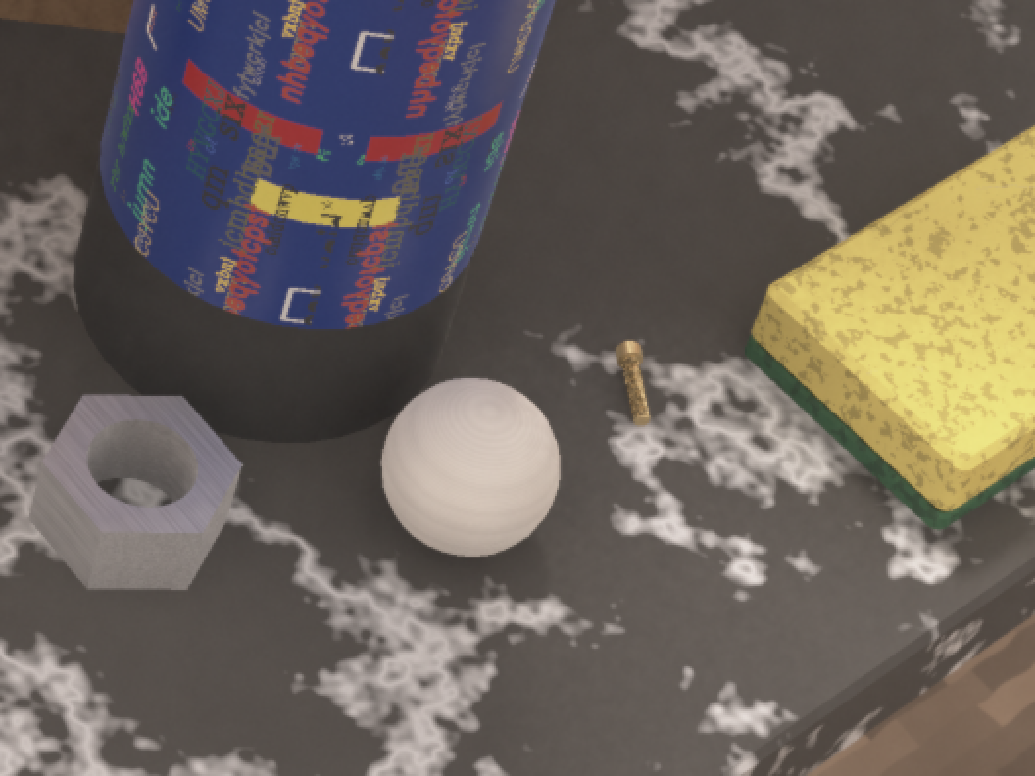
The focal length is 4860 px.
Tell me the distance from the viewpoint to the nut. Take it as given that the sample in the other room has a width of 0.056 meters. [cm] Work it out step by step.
Real span ≈ 4.1 cm
Opposite edges: (53, 445), (215, 538)
Apparent span = √((215 - 53)² + (538 - 445)²) = 187 px
Depth = focal length × real span / apparent span = 4860 × 4.1 / 187 = 106.6 cm
